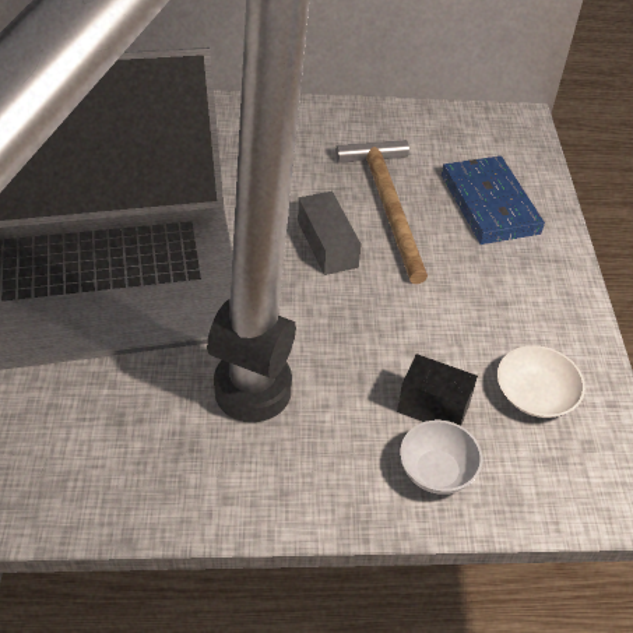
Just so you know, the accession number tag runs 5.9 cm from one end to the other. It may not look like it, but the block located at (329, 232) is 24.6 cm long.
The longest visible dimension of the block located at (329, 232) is 24.6 cm.
